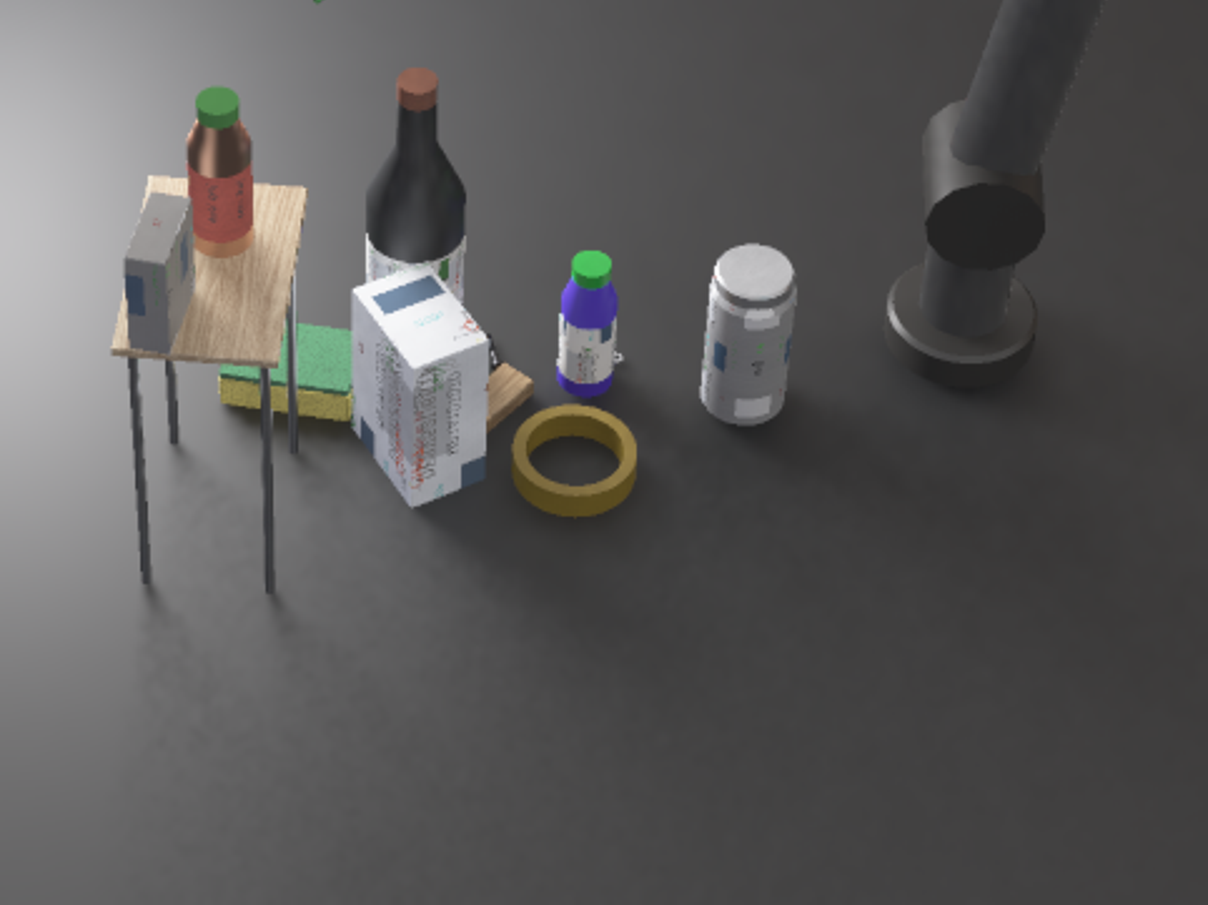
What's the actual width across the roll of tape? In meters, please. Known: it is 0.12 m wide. In reality, the roll of tape is 0.12 m wide.
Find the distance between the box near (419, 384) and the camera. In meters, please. The range from the camera to the box near (419, 384) is 3.46 m.
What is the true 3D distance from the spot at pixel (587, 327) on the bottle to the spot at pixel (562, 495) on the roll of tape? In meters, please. As the crow flies, the spot at pixel (587, 327) on the bottle to the spot at pixel (562, 495) on the roll of tape is 0.18 m.
